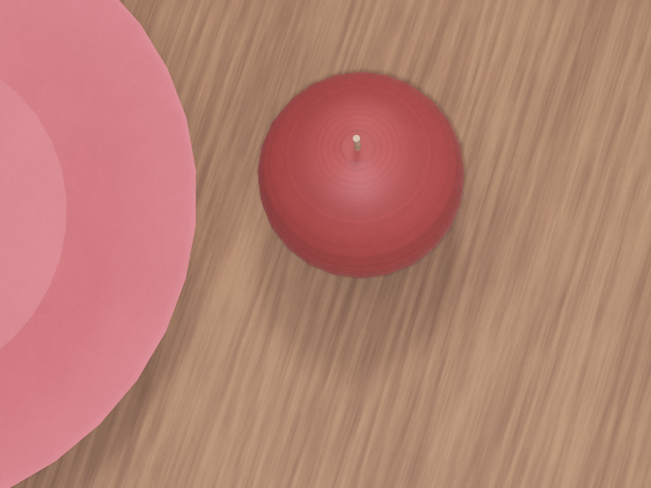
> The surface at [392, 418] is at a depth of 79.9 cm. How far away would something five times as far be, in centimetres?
399.5cm
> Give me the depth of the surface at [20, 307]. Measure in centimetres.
approximately 81cm
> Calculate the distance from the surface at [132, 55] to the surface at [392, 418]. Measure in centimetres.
approximately 13.9cm
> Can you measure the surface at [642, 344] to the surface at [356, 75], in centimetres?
approximately 12.1cm
